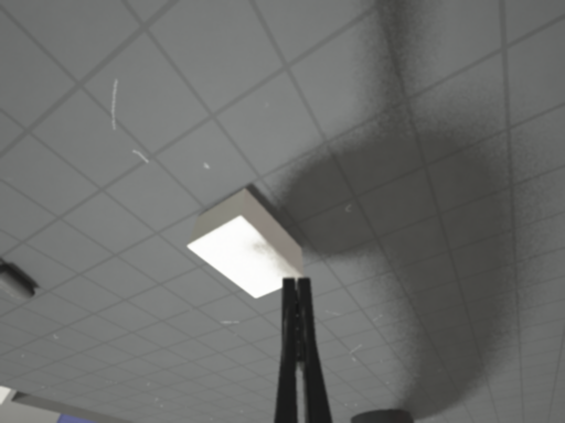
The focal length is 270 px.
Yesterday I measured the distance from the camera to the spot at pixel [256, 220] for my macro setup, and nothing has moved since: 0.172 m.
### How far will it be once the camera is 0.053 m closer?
0.119 m

